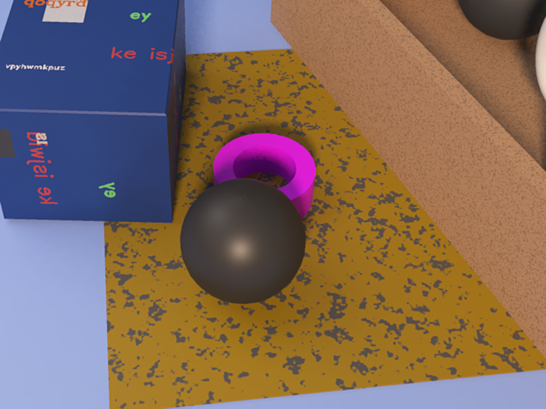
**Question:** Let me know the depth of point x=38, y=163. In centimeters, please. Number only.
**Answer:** 44

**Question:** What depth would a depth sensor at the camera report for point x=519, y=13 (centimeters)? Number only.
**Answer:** 54.3

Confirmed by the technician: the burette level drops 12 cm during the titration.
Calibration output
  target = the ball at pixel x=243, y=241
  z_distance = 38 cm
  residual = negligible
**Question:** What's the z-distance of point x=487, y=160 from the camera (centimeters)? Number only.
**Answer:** 39.9

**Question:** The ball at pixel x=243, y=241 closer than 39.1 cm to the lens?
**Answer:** Yes.

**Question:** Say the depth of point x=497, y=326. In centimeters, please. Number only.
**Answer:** 41.5

